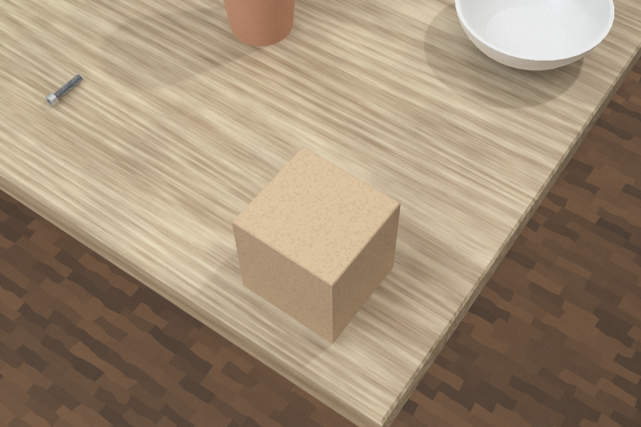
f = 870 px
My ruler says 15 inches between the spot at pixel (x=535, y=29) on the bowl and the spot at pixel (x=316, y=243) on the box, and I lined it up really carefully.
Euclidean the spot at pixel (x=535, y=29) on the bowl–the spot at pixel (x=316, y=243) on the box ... 15 inches.
